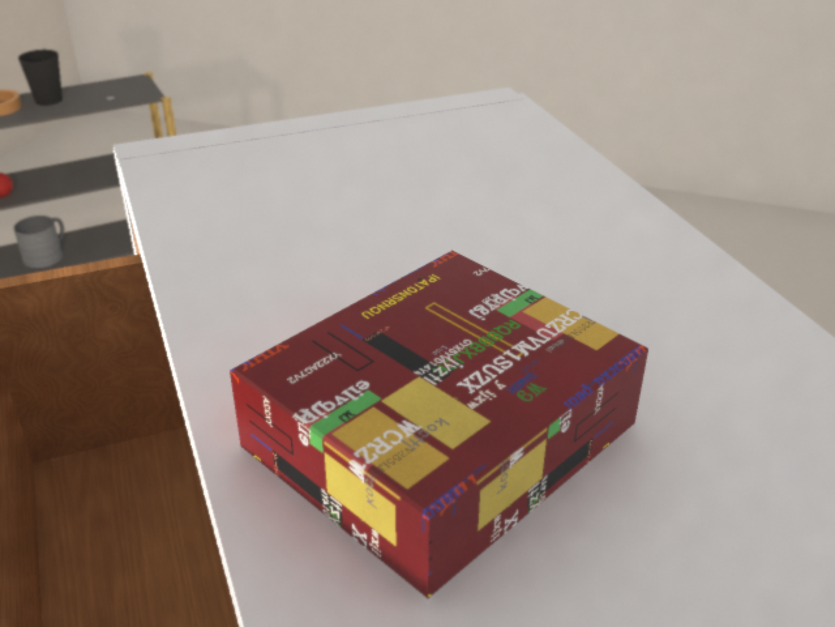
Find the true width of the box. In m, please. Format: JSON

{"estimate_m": 0.09}

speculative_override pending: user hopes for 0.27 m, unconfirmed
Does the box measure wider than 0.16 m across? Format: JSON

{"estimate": false}

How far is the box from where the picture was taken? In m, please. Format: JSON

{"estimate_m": 0.22}

